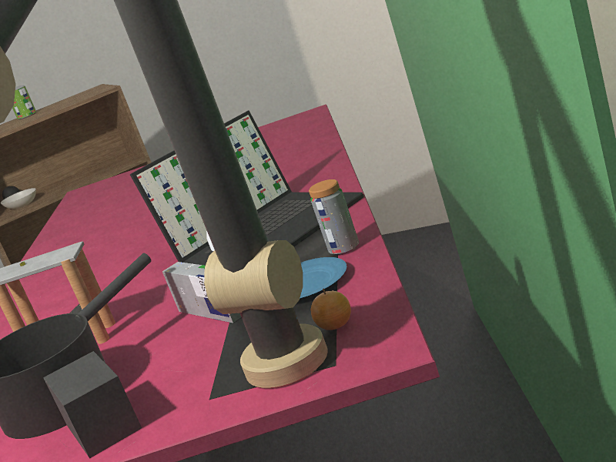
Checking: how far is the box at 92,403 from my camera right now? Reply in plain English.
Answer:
The depth of the box at 92,403 is 125.9 centimetres.
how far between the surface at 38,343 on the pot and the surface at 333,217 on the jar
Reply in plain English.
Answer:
The 3D distance between the surface at 38,343 on the pot and the surface at 333,217 on the jar comes to 57.6 centimetres.
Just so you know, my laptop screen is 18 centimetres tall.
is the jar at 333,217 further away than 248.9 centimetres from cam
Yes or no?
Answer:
no
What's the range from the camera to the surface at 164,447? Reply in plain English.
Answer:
The depth at the surface at 164,447 is 123.4 centimetres.
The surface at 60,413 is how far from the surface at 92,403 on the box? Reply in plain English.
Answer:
A straight line from the surface at 92,403 on the box to the surface at 60,413 would be 15.2 centimetres long.
